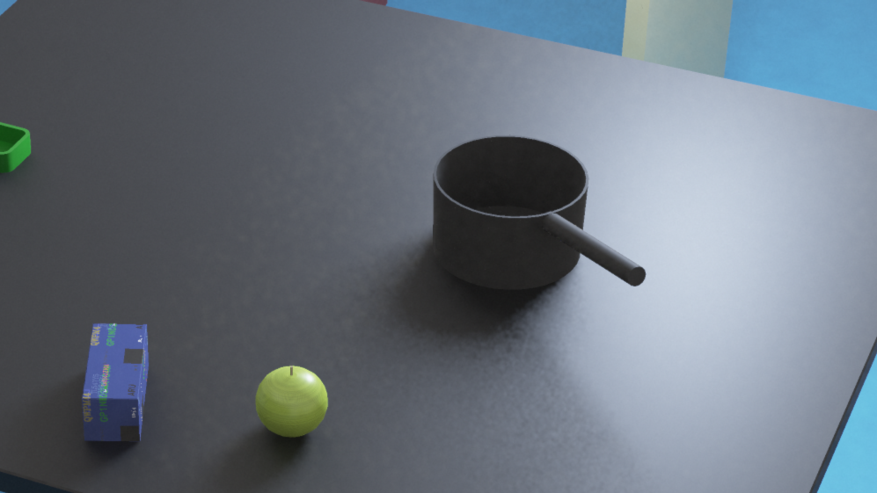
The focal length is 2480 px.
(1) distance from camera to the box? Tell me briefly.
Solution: Approximately 2.47 m.
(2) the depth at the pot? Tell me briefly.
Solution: Approximately 2.82 m.
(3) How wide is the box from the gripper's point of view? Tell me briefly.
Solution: I'd say 0.06 m.
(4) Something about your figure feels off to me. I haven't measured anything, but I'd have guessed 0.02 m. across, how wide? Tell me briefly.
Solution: That'd be about 0.06 m.
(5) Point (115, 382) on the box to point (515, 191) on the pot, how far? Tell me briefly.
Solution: Close to 0.59 m.
